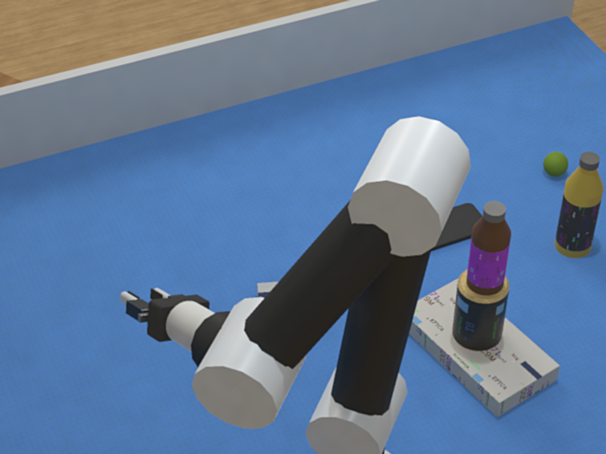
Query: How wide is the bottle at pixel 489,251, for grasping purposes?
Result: approximately 0.05 metres
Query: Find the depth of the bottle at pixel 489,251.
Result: approximately 1.75 metres
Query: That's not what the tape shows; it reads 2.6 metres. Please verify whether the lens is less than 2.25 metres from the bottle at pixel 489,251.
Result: no
